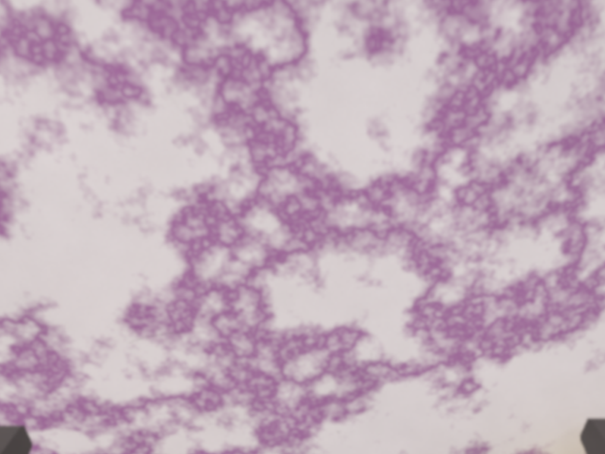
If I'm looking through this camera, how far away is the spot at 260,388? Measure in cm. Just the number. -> 22.4
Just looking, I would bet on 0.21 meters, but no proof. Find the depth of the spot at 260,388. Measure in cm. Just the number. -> 22.4
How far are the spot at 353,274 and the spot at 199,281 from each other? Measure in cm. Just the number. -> 6.2
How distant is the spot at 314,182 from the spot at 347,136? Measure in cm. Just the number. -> 2
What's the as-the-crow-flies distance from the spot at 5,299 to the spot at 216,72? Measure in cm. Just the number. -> 12.6
